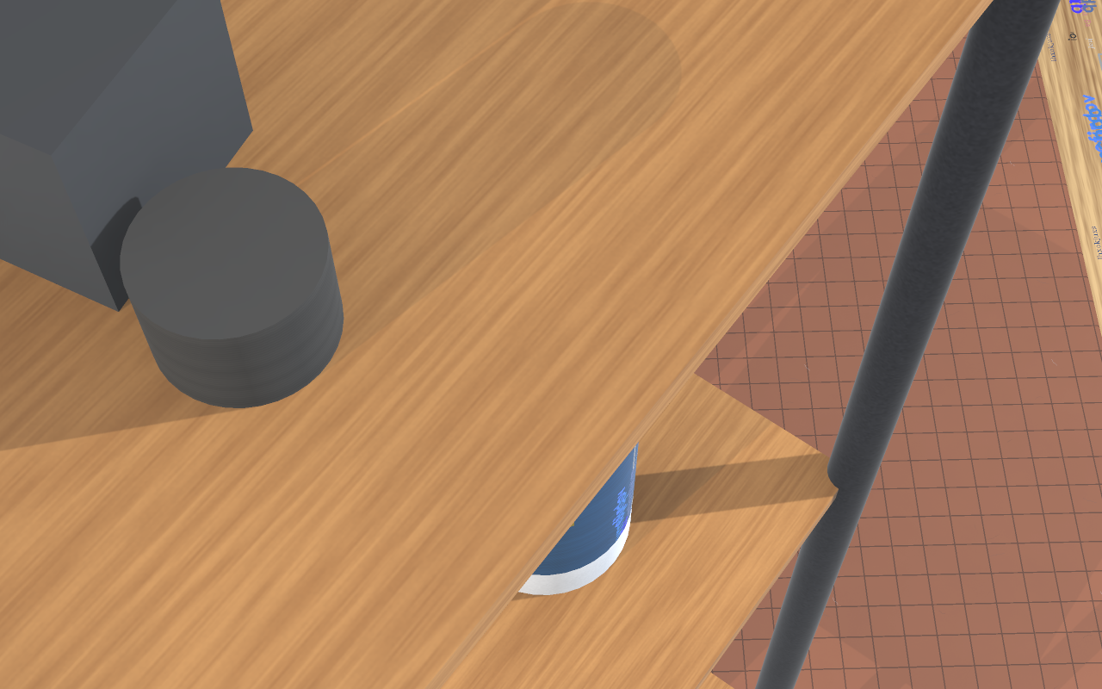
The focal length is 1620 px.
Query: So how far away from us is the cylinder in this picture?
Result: The distance from the camera to the cylinder is 9.1 inches.
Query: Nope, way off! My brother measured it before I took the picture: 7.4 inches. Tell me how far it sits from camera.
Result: The depth of the cylinder is 7.4 inches.
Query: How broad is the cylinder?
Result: The span of the cylinder from edge to edge is 0.9 inches.
